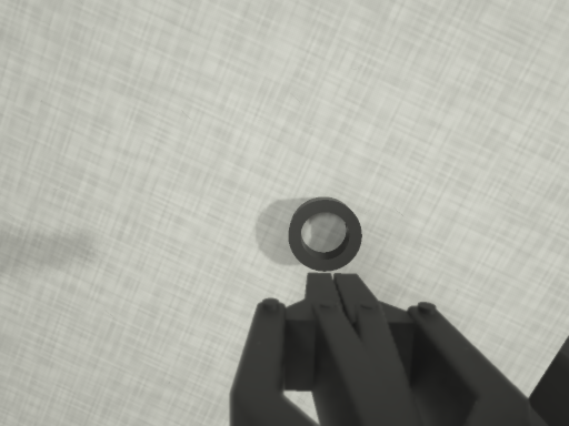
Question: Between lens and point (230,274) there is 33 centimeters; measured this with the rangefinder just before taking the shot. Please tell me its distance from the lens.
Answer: 33 centimeters

